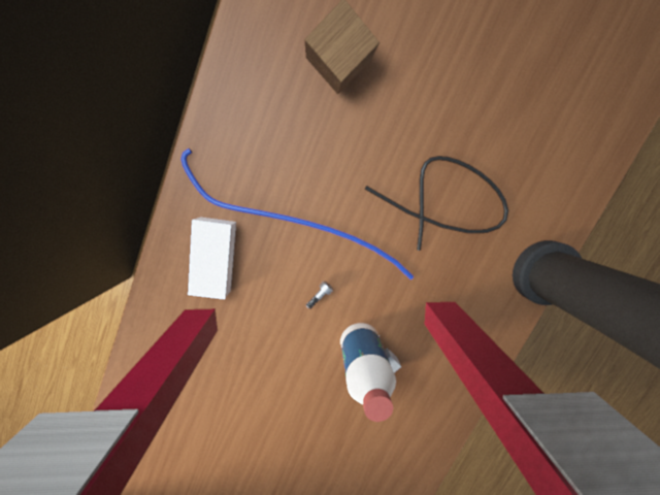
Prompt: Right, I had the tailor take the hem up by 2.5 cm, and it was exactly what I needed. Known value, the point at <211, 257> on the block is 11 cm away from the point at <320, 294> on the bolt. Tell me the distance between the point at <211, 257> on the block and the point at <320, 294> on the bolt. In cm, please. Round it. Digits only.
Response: 11

